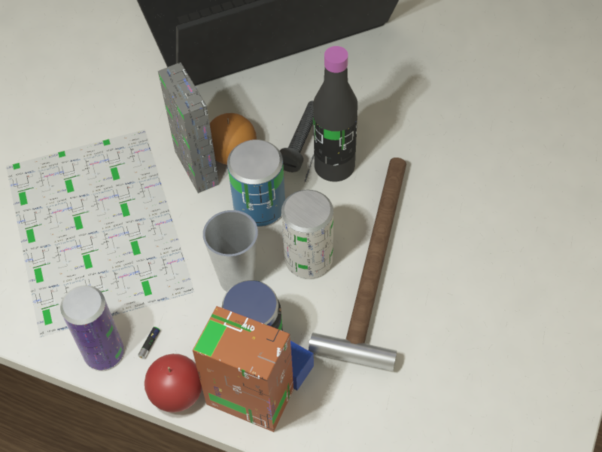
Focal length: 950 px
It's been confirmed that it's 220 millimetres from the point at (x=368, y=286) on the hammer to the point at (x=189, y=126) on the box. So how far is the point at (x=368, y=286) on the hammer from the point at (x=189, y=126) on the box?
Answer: 220 millimetres.
